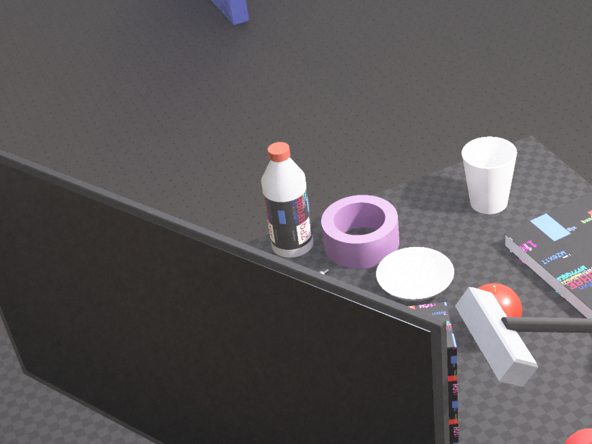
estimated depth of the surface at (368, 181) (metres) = 2.96
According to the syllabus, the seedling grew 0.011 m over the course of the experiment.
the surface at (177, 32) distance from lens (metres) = 3.75
